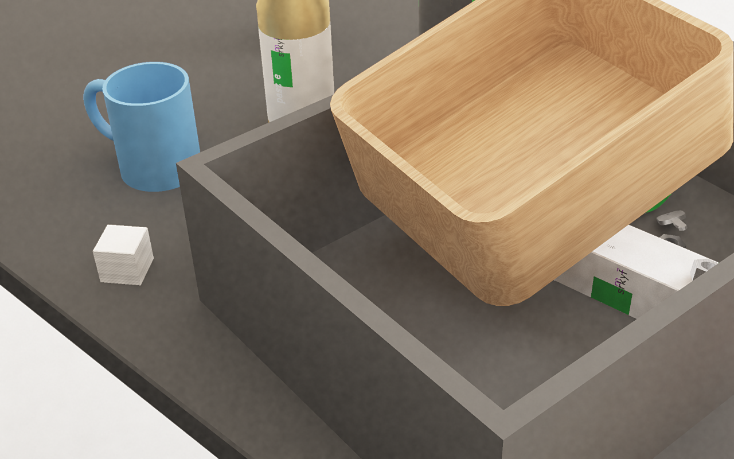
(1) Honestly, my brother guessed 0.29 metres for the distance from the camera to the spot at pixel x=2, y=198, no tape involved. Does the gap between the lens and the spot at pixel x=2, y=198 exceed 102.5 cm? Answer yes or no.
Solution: No.
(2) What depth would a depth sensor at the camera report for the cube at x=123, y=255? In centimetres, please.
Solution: The cube at x=123, y=255 sits about 74.3 cm away.
